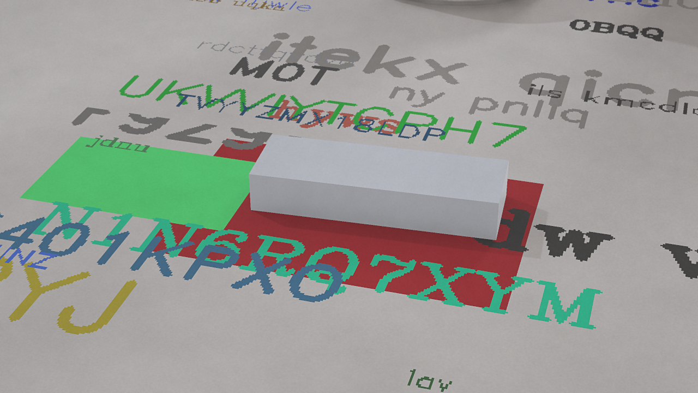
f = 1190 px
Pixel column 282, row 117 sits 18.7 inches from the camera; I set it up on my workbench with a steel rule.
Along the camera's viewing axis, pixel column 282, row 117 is 18.7 inches out.
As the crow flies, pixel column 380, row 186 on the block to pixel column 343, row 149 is 1.1 inches.
